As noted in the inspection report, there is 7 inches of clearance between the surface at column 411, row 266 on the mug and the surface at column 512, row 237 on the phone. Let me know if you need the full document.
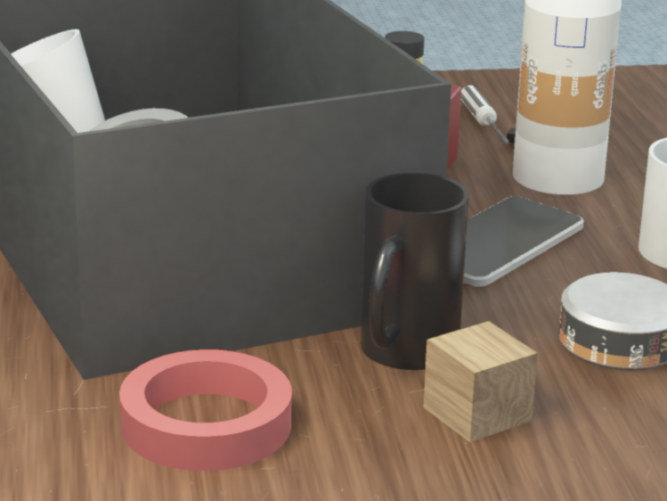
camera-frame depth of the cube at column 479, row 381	33 inches
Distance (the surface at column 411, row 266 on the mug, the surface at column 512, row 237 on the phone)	7 inches
